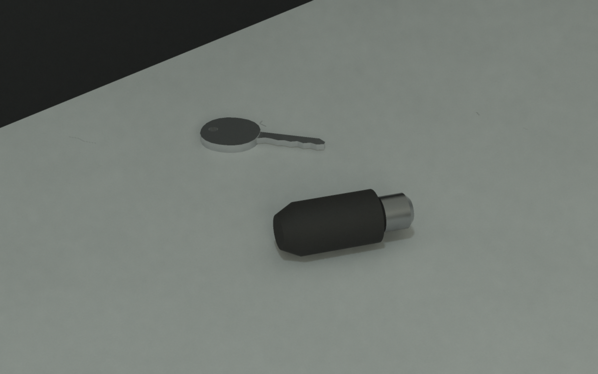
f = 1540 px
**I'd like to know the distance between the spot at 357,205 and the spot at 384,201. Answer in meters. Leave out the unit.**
0.013

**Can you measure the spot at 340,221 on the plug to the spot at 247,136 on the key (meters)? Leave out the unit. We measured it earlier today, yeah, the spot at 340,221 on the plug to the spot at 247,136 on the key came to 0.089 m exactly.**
0.089

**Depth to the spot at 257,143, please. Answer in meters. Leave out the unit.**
0.594

